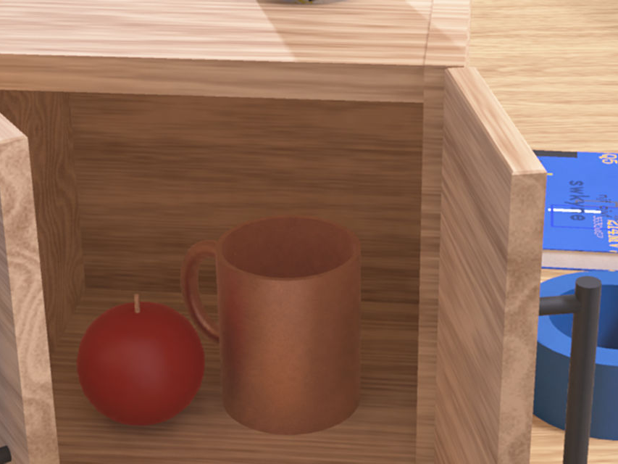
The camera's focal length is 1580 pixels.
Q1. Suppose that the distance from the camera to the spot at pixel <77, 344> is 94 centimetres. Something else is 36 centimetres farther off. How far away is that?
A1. 130 centimetres

